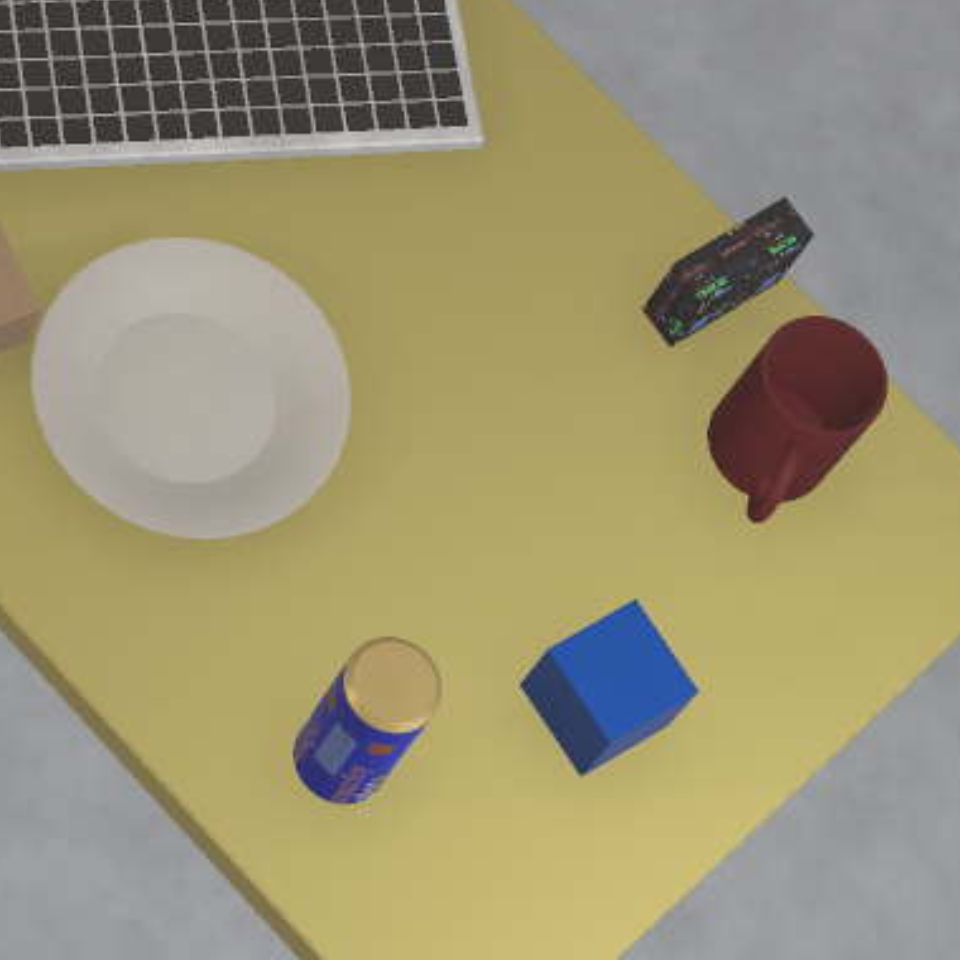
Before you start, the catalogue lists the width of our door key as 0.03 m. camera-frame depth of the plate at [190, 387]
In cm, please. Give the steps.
Real span: about 18.3 cm
Edge pixels: (34, 387), (349, 387)
Span in the image = 349 - 34 = 315 px
Focal length: about 4530 px
Distance = focal length * real span / span in the image = 4530 * 18.3 / 315 = 263.2 cm
